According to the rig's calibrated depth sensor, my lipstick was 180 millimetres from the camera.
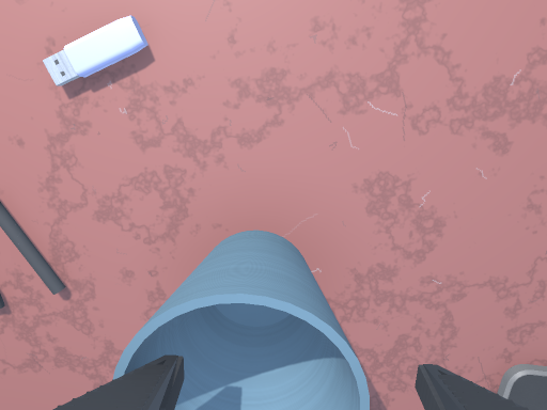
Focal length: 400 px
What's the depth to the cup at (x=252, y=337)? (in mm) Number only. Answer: 207
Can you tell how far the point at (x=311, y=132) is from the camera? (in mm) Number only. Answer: 191
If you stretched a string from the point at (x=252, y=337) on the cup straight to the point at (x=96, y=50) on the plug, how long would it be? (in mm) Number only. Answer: 156
